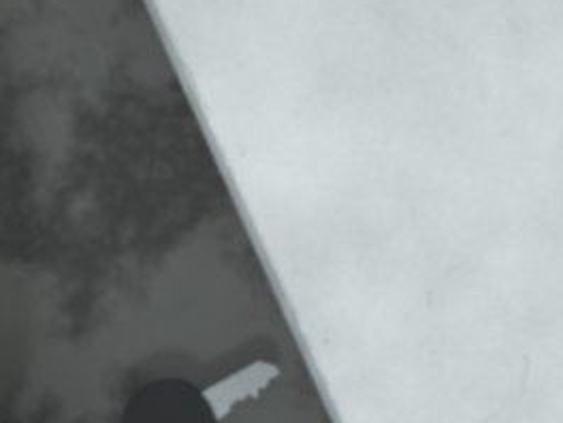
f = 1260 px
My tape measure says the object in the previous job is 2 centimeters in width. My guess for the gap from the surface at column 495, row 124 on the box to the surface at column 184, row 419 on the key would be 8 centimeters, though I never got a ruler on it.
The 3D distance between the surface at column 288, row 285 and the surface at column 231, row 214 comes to 5 centimeters.
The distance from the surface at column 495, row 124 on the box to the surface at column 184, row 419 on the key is 10 centimeters.
